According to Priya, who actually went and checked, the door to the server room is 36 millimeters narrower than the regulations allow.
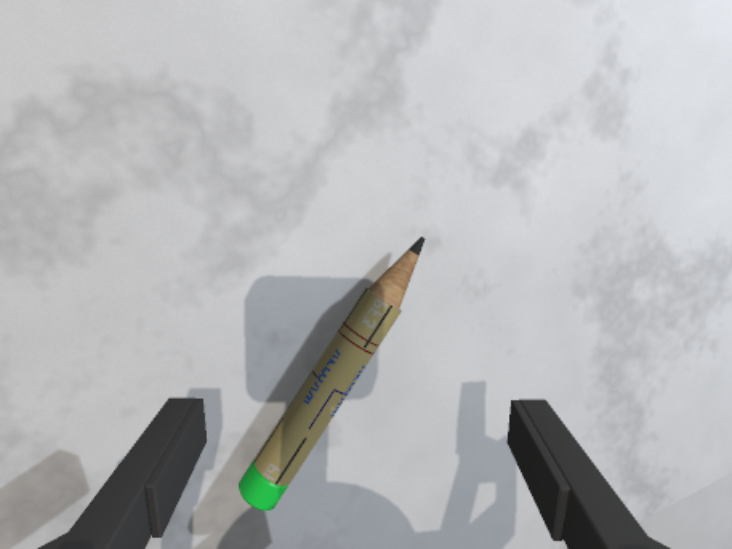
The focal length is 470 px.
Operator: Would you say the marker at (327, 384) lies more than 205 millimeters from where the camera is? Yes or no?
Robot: no
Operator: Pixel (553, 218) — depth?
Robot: Pixel (553, 218) is at a depth of 193 millimeters.
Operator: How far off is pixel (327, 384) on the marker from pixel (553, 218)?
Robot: Taking depth into account, pixel (327, 384) on the marker and pixel (553, 218) are 112 millimeters apart.
